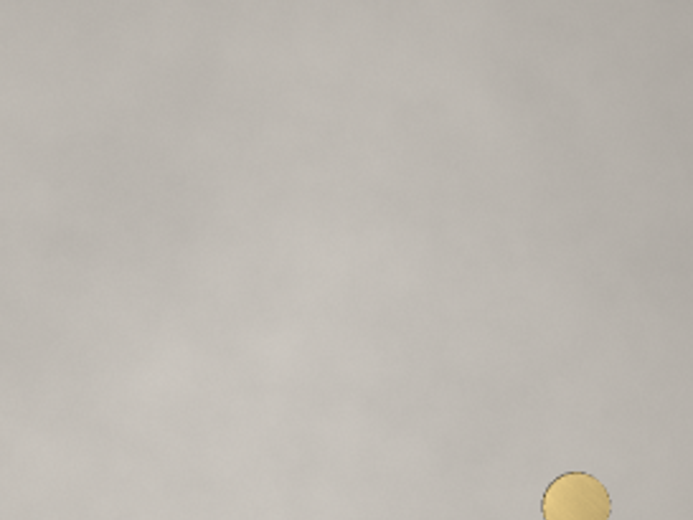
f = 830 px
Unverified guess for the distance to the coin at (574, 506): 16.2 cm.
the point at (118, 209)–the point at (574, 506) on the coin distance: 16 cm
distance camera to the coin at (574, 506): 23.4 cm
